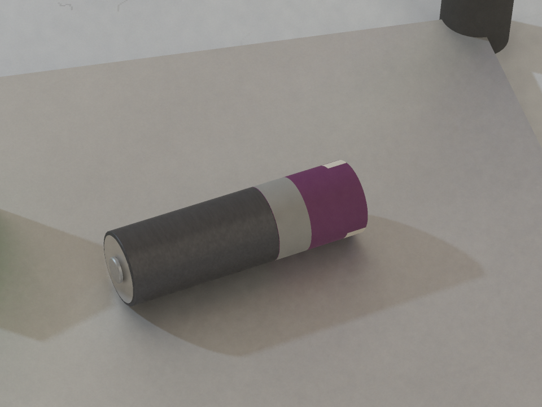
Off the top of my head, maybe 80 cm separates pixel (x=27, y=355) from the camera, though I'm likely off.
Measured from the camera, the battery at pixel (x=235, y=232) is 65.4 cm away.
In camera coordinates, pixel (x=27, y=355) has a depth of 64.3 cm.
